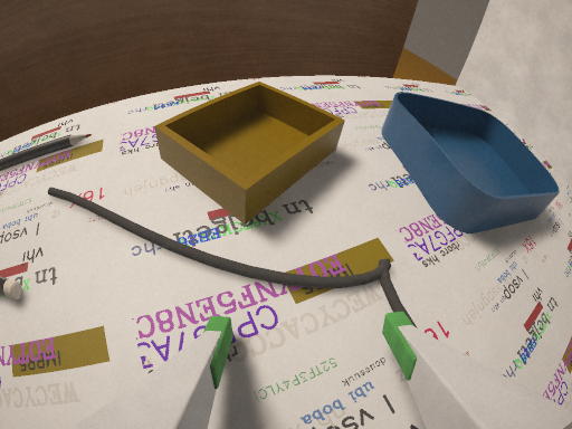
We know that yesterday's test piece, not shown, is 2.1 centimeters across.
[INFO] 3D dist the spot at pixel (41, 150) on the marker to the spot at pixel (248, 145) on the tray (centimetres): 19.1
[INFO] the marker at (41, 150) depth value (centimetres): 17
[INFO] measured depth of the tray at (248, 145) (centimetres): 20.6
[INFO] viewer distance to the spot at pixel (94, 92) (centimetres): 37.4
